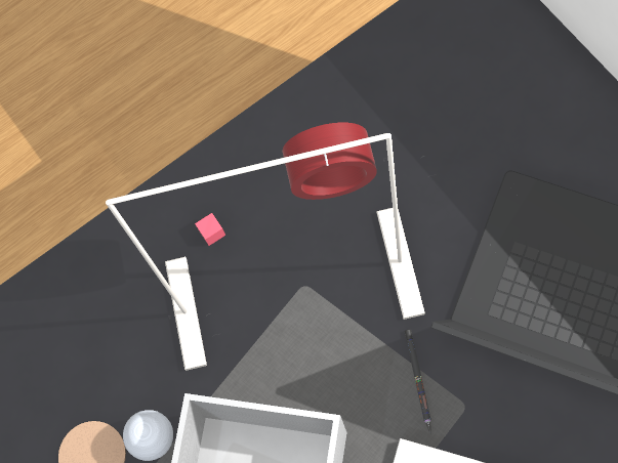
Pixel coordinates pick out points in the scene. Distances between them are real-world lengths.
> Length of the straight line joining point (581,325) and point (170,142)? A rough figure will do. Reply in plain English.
Estimated: 1.2 m.
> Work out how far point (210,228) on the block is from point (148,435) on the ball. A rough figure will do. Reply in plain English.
It comes to 0.3 m.
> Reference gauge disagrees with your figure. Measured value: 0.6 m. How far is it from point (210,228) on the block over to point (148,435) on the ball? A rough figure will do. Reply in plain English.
That's given as 0.6 m.
